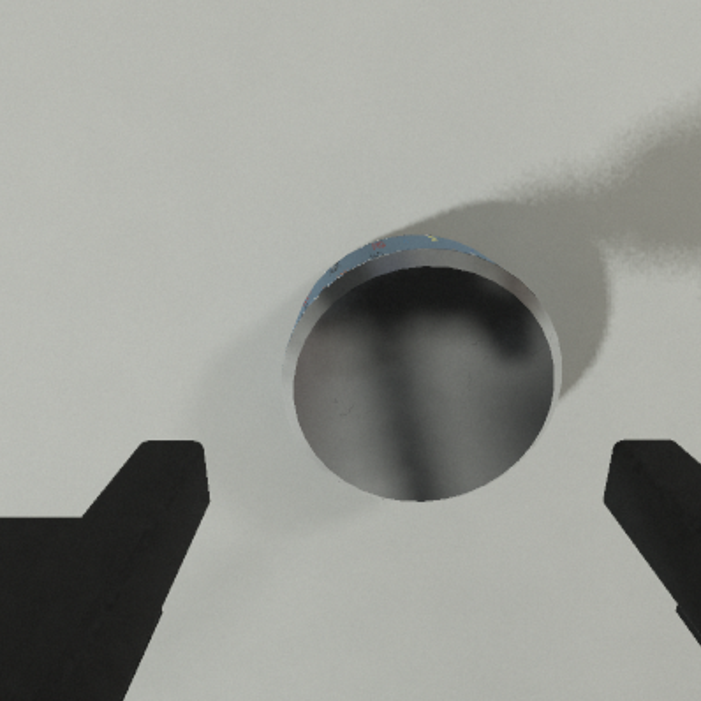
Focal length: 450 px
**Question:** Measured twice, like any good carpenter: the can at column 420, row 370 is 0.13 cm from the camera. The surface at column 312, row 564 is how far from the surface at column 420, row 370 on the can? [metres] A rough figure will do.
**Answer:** roughly 0.12 metres

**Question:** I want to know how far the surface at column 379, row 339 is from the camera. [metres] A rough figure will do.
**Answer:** roughly 0.13 metres

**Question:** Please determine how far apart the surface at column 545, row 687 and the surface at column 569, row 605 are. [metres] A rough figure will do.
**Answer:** roughly 0.05 metres

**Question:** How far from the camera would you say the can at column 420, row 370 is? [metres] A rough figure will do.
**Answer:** I think there's been a mix-up: it looks like 0.13 metres, not 0.13 cm.

